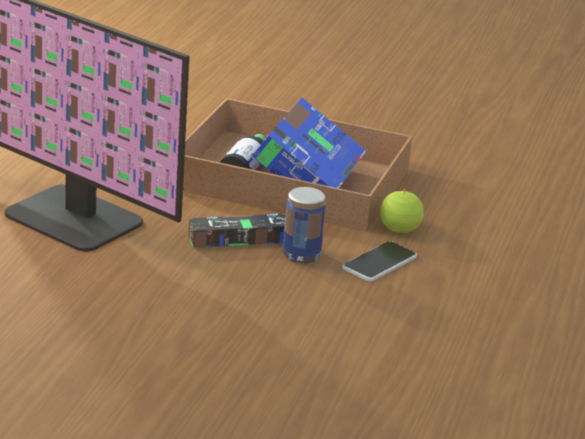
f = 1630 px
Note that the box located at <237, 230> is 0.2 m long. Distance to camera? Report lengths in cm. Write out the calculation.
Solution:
Real size = 20.0 cm, as given
Edge pixels: (188, 233), (284, 228)
Apparent size = √((284 - 188)² + (233 - 228)²) = 96 px
Distance = focal length × real size / apparent size = 1630 × 20.0 / 96 = 339.6 cm
